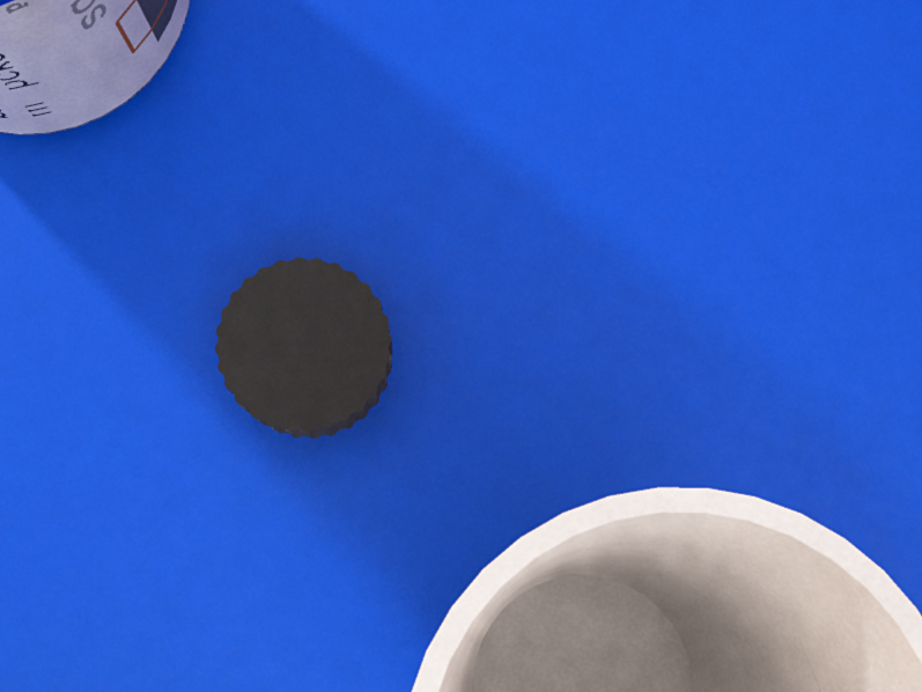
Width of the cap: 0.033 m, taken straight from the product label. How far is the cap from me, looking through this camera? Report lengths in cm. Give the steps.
Actual size ~ 3.3 cm, as given
Edges: (215, 347), (391, 347)
Size in the image = 391 - 215 = 176 px
Focal length ~ 1190 px
Distance from the camera = focal length * actual size / size in the image = 1190 * 3.3 / 176 = 22.3 cm
